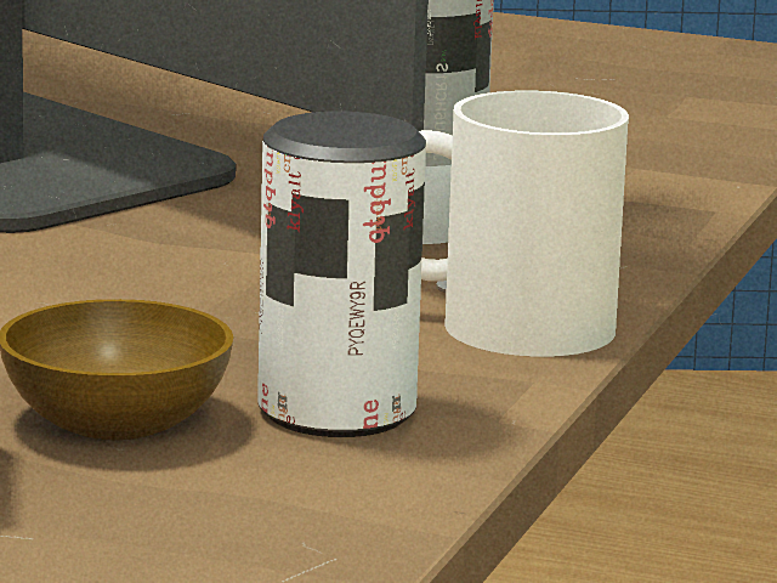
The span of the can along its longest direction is 13.3 centimeters.
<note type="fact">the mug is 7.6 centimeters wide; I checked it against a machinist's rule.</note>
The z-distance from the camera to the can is 116.2 centimeters.
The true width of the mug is 7.6 centimeters.
